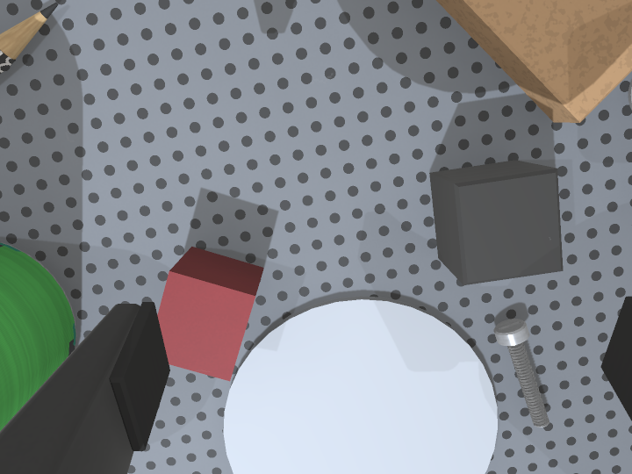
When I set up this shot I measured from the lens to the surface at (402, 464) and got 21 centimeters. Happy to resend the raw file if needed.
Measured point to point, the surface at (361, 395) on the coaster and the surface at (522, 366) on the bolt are 5.9 centimeters apart.
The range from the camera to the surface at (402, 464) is 21 centimeters.
